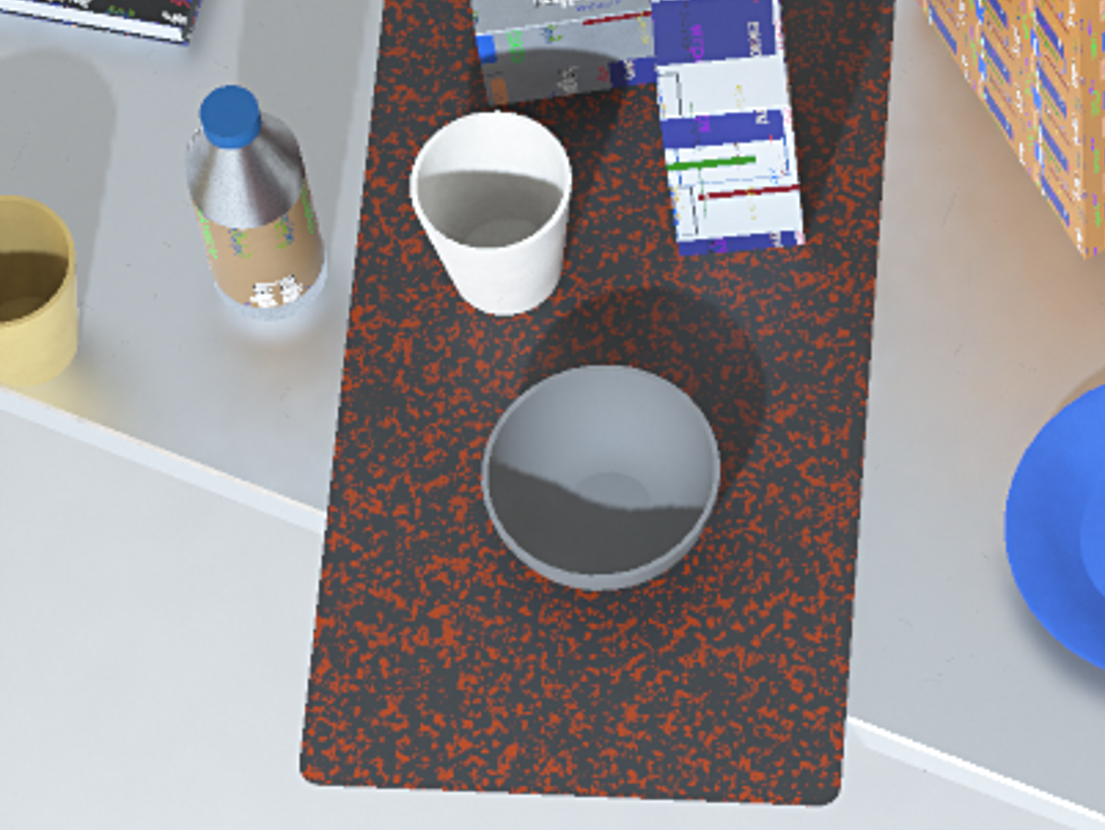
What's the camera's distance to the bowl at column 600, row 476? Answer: ~3.41 m
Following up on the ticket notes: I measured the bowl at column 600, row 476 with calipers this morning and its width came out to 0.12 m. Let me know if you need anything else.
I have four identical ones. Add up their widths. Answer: 0.48 m
